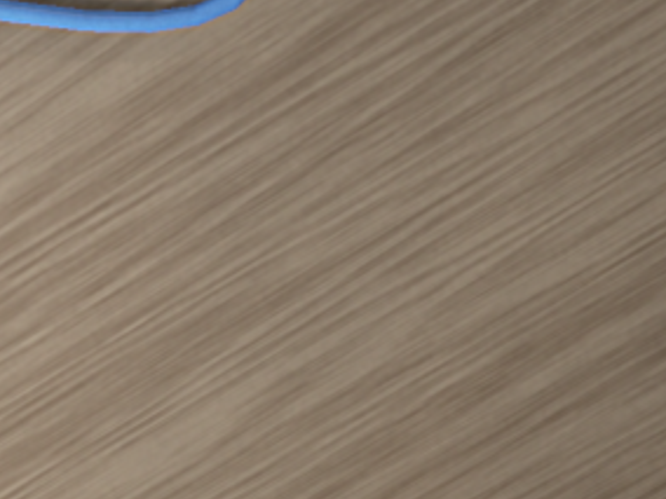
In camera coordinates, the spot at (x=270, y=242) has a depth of 11.1 inches.
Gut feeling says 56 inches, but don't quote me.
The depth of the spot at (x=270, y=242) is 11.1 inches.
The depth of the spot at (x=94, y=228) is 10.5 inches.
